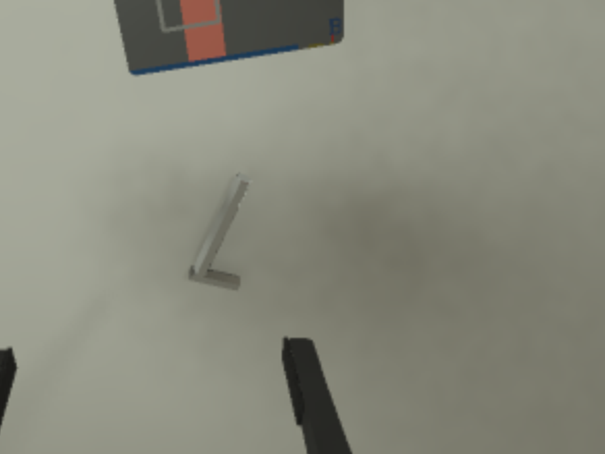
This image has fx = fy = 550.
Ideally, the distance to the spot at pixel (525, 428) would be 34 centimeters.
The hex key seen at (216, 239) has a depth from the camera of 26 centimeters.
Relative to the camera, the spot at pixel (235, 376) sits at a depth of 34 centimeters.
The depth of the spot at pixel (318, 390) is 14 centimeters.
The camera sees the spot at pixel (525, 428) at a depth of 43 centimeters.
